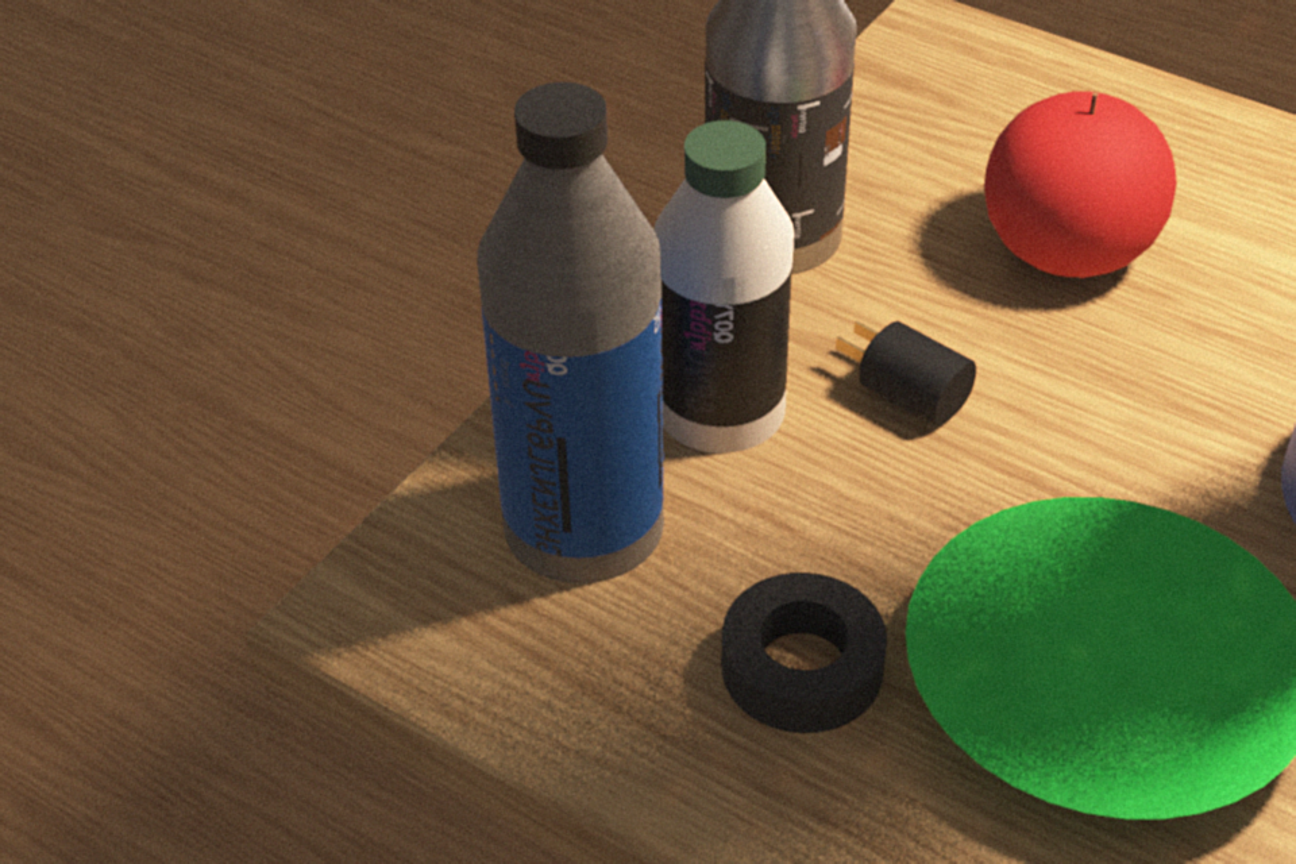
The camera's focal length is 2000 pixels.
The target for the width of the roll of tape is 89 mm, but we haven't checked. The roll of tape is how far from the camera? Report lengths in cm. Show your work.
True span ~ 5.9 cm
Opposite edges: (721, 652), (884, 652)
Span in the image = 884 - 721 = 163 px
Depth = focal length * true span / span in the image = 2000 * 5.9 / 163 = 72.4 cm
